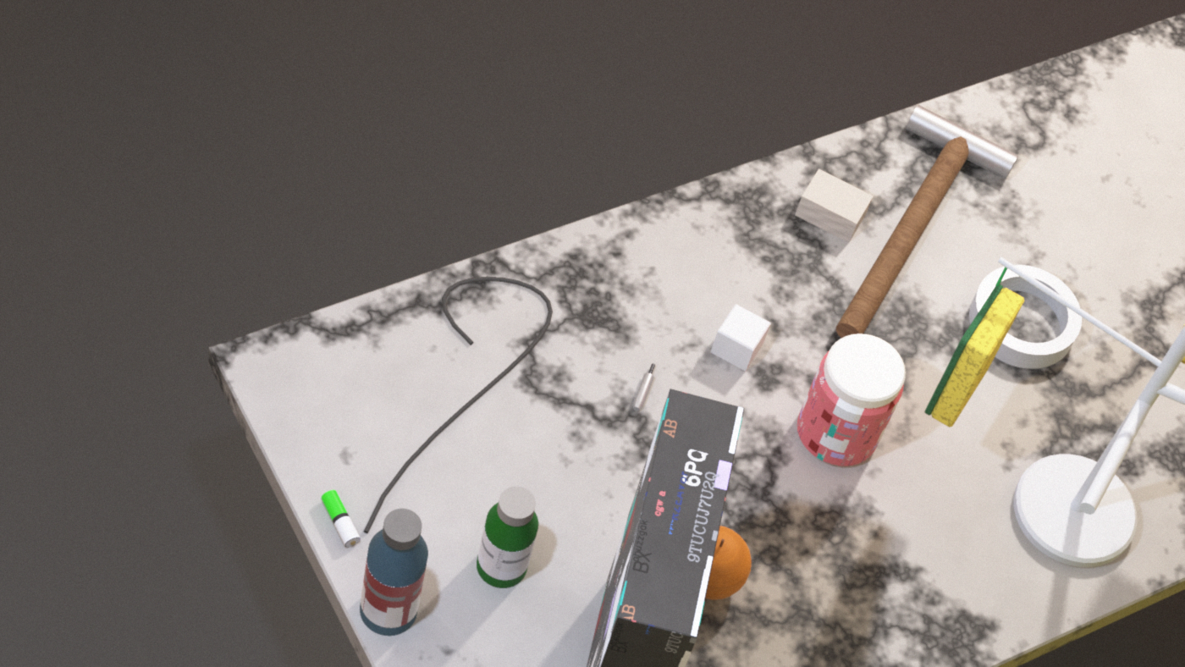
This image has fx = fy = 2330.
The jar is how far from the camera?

1.99 m

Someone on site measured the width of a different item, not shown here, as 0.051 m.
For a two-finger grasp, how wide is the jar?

0.07 m

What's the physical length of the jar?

0.12 m

